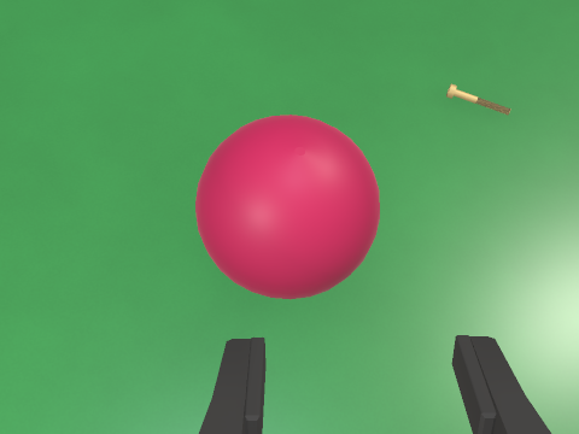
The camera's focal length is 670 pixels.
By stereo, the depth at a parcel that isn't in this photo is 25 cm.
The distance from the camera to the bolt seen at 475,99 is 27.7 cm.
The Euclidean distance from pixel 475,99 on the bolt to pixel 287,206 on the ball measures 13.2 cm.
